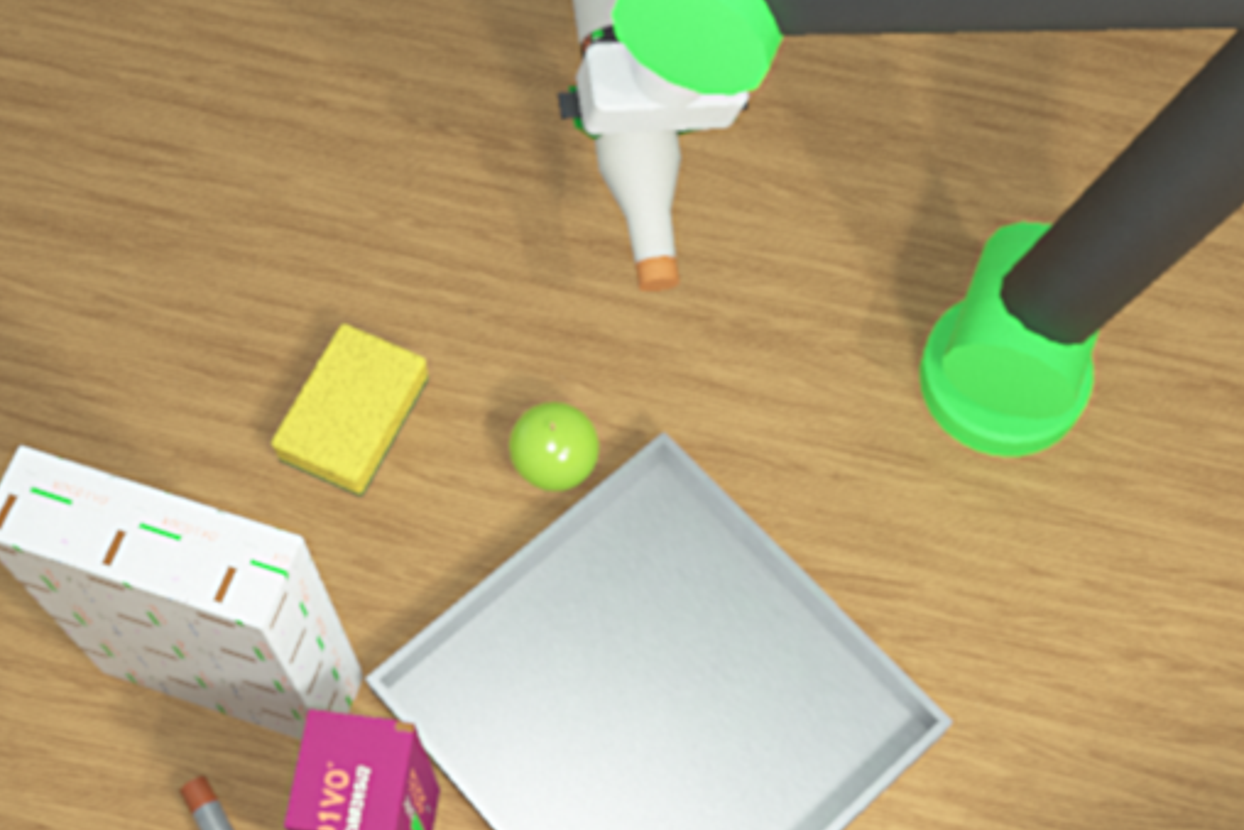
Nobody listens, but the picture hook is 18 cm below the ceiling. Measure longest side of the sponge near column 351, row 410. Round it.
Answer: Approx. 12 cm.
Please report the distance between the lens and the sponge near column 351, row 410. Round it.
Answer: Approx. 135 cm.
